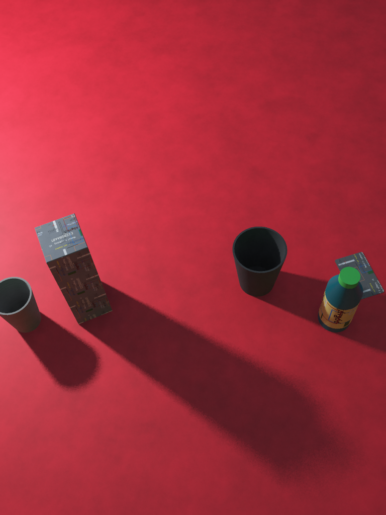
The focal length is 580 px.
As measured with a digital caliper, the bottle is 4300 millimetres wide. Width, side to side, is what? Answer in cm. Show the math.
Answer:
4300 millimetres can't be right, so I'll go by the picture.
Depth ≈ 88.6 cm
Edges: (324, 293), (358, 305)
Apparent size = √((358 - 324)² + (305 - 293)²) = 36 px
Physical size = depth · apparent size / focal length = 88.6 · 36 / 580 = 5.5 cm
